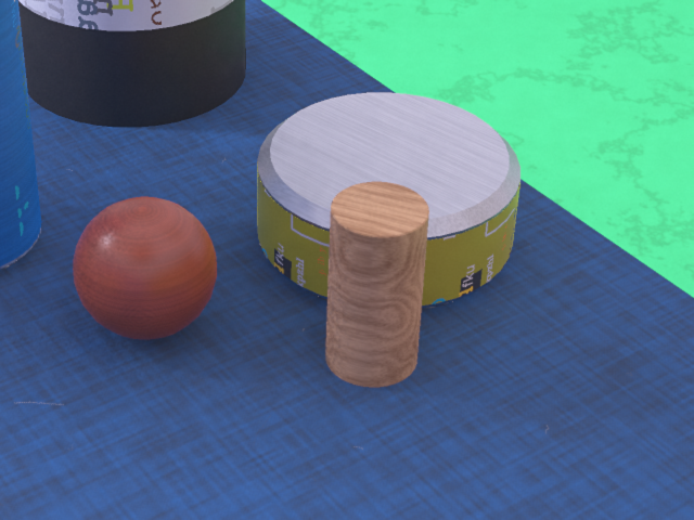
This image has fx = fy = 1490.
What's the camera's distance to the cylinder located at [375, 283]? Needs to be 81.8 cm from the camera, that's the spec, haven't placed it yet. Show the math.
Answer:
Real size ~ 6.0 cm
Opposite edges: (367, 386), (382, 182)
Size in pixels = sqrt((382 - 367)**2 + (386 - 182)**2) = 205 px
Depth = focal length * real size / size in pixels = 1490 * 6.0 / 205 = 43.6 cm
